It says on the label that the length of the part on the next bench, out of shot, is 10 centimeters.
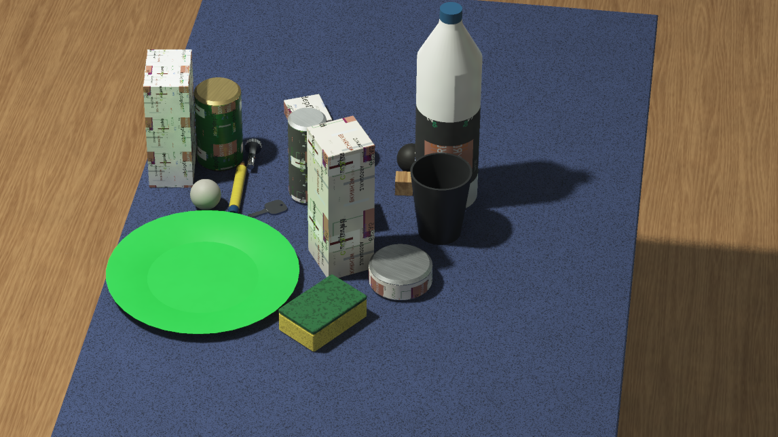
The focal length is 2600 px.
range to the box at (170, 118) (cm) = 357
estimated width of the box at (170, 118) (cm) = 7
